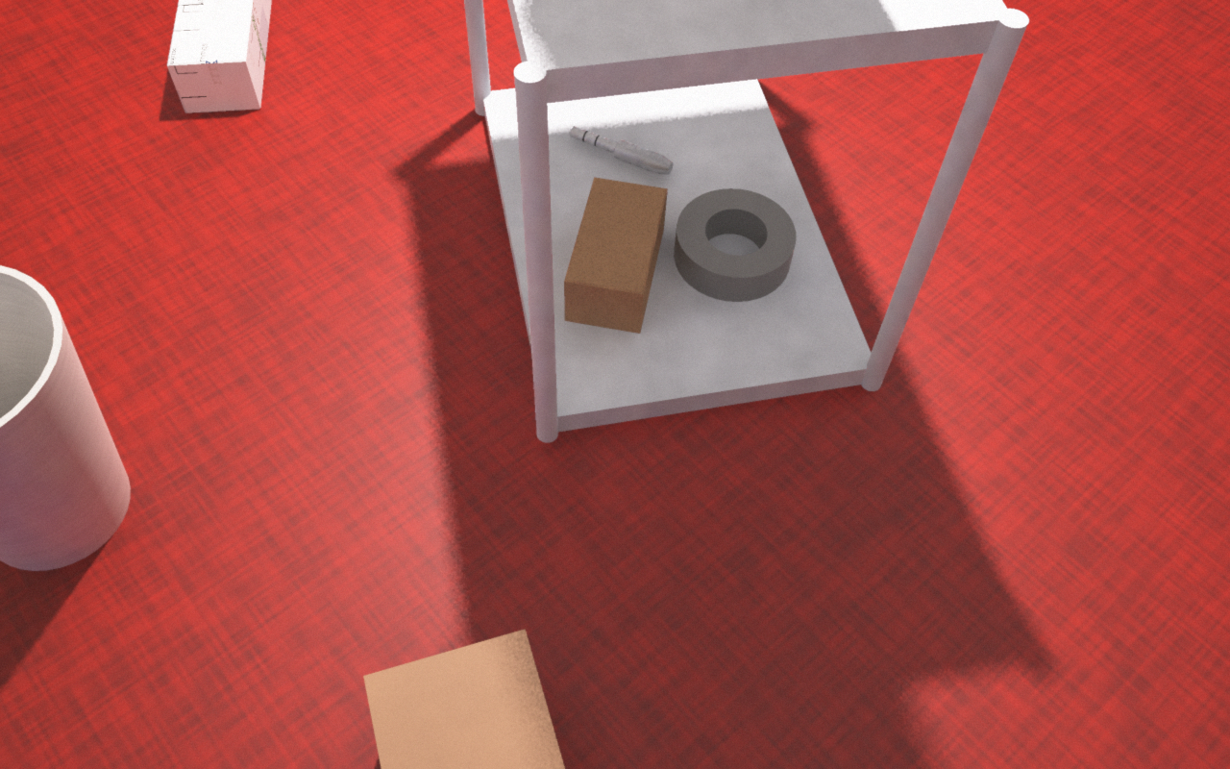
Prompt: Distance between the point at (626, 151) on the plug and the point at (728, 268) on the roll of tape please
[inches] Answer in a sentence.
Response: The distance from the point at (626, 151) on the plug to the point at (728, 268) on the roll of tape is 4.2 inches.

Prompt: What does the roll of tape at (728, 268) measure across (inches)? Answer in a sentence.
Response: Edge to edge, the roll of tape at (728, 268) spans 2.4 inches.

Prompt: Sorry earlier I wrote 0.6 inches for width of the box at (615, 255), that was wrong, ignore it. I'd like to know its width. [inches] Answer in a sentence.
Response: The box at (615, 255) has a width of 1.6 inches.

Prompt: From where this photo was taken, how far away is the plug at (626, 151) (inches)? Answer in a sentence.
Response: Relative to the camera, the plug at (626, 151) sits at a depth of 23.4 inches.

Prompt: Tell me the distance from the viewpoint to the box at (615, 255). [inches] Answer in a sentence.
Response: The camera depth at the box at (615, 255) is 20.5 inches.

